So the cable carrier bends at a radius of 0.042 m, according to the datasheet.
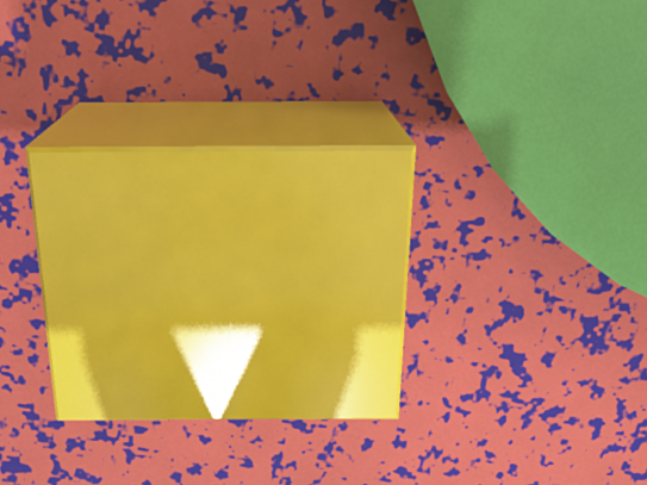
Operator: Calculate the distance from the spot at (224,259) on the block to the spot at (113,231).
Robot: 0.019 m
